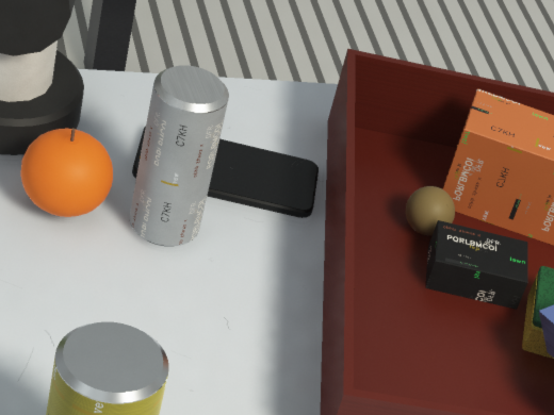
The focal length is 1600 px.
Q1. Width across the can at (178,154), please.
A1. 5 centimeters

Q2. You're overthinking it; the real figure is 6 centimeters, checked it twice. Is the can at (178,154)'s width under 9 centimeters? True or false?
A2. true

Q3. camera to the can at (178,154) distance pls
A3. 131 centimeters

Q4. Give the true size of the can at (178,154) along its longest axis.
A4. 16 centimeters

